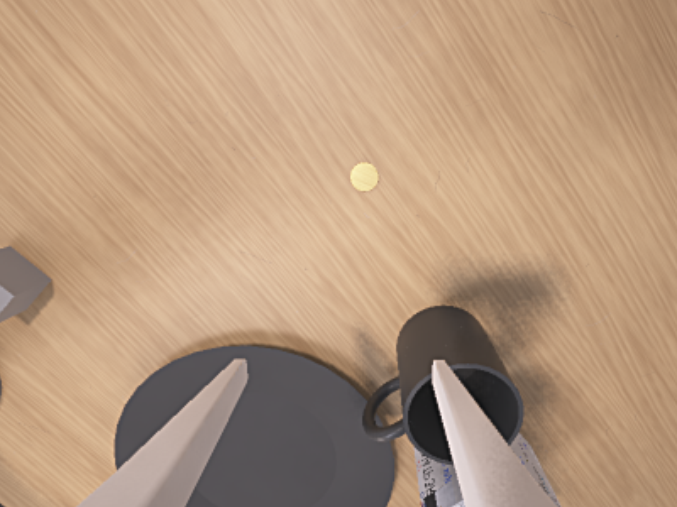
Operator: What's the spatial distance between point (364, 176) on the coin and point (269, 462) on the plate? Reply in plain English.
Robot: roughly 0.276 m
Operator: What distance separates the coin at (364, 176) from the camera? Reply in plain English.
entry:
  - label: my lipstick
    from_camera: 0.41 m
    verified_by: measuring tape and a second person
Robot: 0.321 m from the camera.
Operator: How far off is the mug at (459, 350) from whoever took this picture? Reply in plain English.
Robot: Approximately 0.269 m.
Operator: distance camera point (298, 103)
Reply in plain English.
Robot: About 0.314 m.
